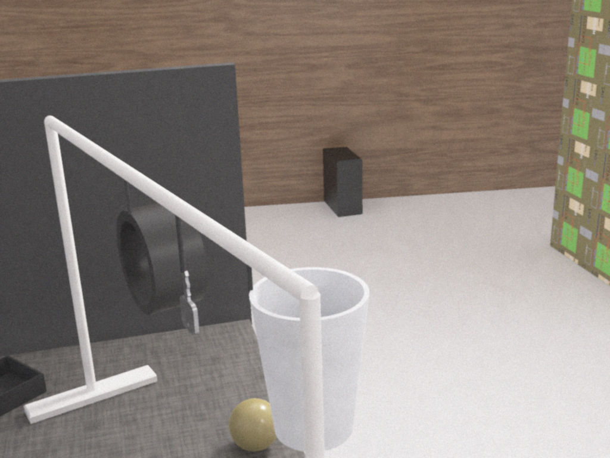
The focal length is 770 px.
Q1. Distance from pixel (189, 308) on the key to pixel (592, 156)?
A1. 2416 millimetres

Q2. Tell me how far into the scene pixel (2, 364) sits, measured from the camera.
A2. 1008 millimetres

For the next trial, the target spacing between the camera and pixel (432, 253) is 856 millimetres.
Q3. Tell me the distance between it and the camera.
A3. 3035 millimetres

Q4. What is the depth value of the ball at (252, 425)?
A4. 823 millimetres

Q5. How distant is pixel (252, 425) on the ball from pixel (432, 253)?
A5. 2285 millimetres

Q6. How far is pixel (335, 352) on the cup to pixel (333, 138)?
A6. 3126 millimetres

